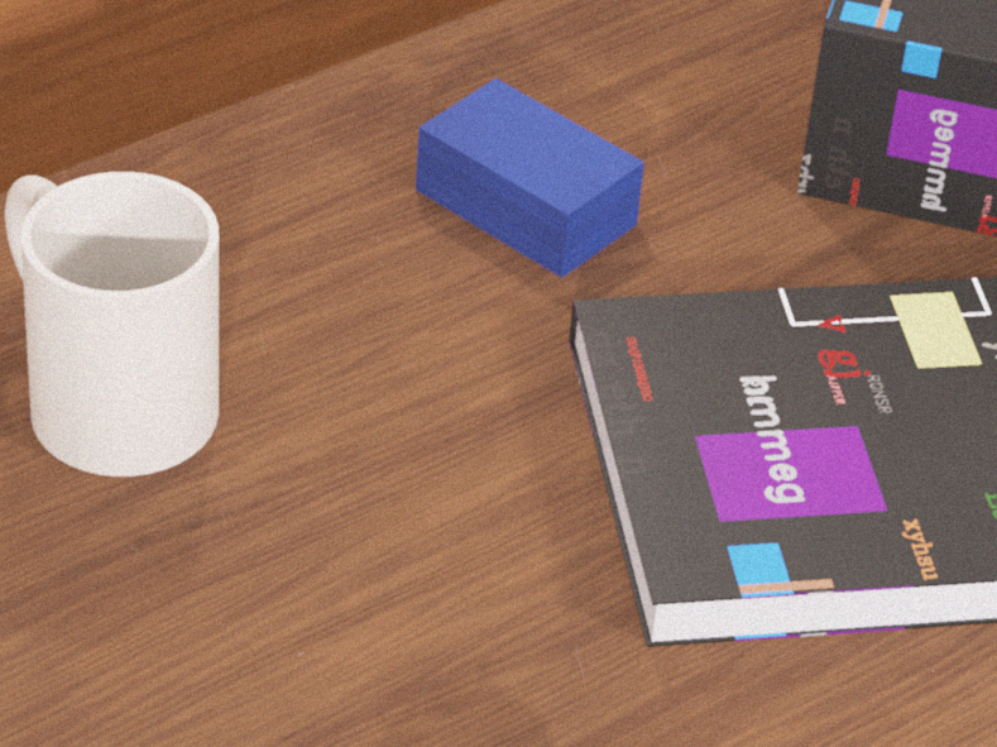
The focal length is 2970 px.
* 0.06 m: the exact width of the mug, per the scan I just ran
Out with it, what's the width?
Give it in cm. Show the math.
Actual size = 6.0 cm, as given
There's nothing to calculate: the width is 6.0 cm.
